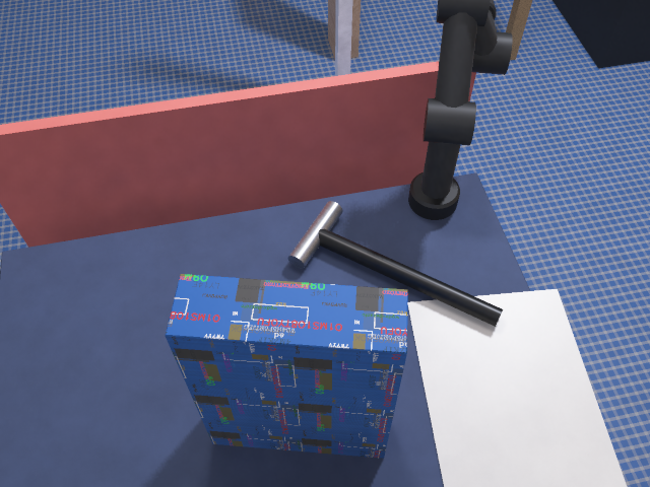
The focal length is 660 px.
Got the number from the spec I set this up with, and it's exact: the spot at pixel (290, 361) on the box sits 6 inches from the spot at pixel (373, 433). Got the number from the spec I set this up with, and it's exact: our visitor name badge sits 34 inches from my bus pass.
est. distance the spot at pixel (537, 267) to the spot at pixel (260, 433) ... 48 inches
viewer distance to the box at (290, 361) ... 19 inches
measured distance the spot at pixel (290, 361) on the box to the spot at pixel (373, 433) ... 6 inches
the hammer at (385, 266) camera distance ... 29 inches
